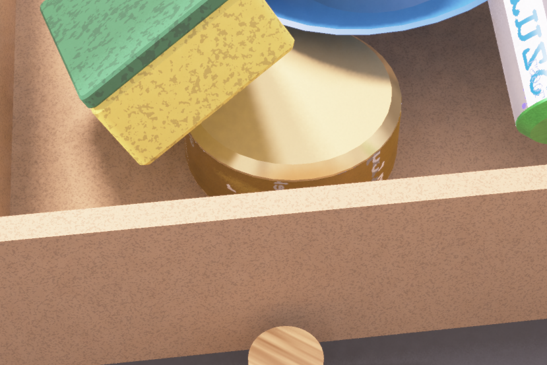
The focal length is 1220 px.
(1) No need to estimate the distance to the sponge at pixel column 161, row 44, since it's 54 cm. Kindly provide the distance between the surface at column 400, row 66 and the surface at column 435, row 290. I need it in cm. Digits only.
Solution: 18.1
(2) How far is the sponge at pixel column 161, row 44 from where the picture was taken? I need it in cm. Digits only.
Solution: 54
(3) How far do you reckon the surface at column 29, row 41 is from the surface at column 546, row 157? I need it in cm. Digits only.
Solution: 30.6
